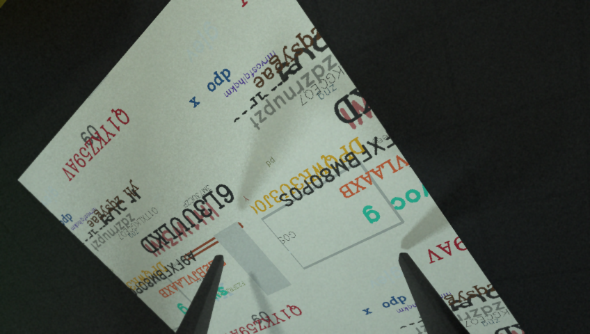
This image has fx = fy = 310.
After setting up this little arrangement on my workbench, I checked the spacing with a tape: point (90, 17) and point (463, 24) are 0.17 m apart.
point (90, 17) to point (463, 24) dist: 0.17 m
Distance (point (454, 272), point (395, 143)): 0.08 m
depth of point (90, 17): 0.15 m
